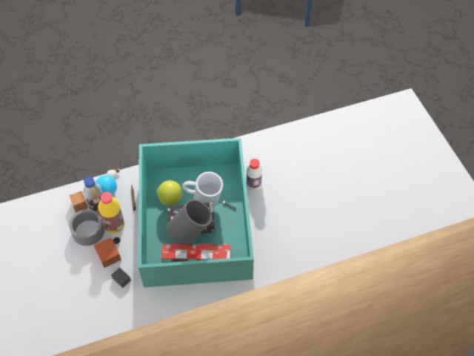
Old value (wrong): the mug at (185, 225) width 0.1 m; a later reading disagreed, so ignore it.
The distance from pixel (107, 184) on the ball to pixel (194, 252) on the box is 0.34 m.
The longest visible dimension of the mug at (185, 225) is 0.13 m.
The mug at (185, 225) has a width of 0.08 m.
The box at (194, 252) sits 1.79 m from the camera.
